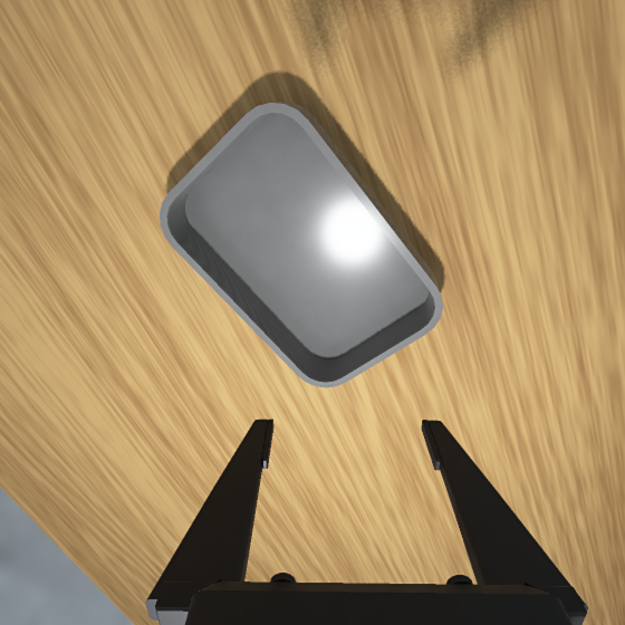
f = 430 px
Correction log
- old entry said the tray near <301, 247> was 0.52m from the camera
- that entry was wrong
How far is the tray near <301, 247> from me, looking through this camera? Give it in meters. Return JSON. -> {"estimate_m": 0.386}
